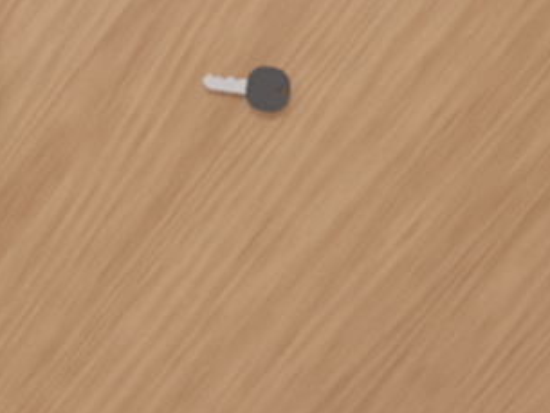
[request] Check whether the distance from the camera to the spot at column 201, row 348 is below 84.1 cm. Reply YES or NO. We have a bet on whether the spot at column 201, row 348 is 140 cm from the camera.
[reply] YES
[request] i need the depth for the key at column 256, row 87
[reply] around 38.5 cm
